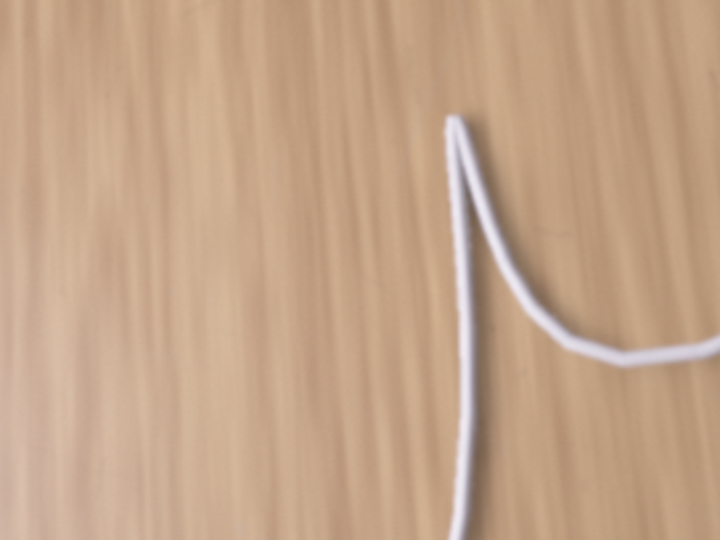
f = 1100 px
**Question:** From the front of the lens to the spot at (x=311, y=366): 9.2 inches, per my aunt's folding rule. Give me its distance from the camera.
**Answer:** 9.2 inches

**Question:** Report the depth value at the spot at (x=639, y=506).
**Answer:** Approx. 8.4 inches

